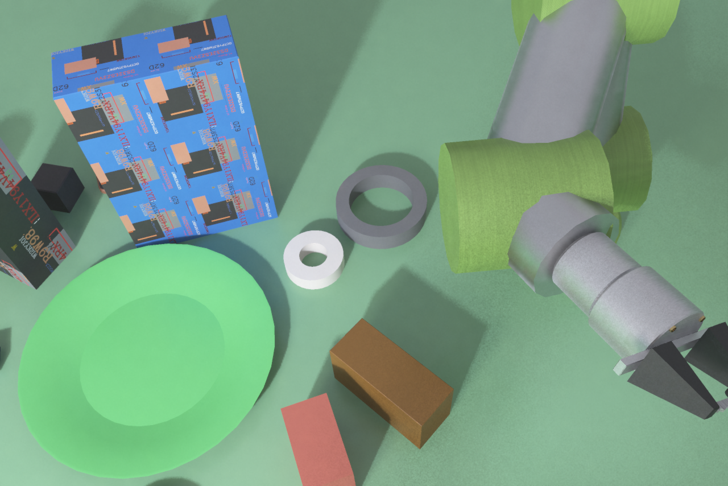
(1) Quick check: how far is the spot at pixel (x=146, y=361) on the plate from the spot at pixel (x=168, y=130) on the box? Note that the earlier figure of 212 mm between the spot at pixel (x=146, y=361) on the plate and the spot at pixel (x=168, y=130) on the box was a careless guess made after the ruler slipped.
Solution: Roughly 242 mm.
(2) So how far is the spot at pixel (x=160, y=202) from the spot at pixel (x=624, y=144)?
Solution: ~481 mm
